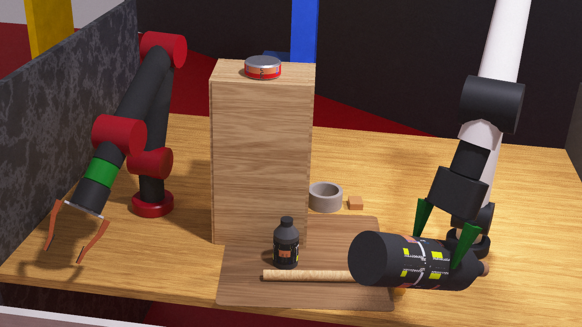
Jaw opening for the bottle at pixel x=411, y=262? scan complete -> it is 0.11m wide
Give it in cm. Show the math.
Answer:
Actual size ≈ 11.0 cm (as stated)
Answer: 11.0 cm
